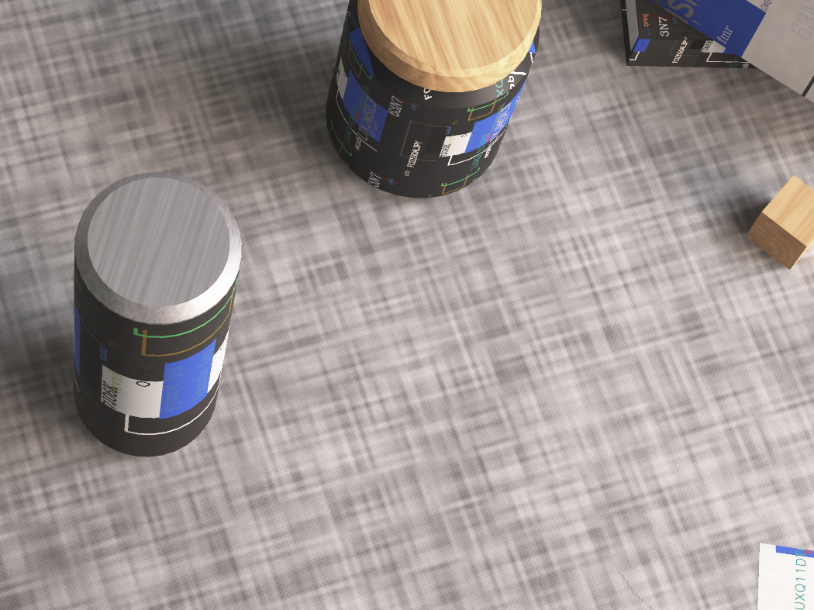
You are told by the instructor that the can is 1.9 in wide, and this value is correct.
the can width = 1.9 in.
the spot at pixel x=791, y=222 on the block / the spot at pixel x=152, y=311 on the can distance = 10.5 in.
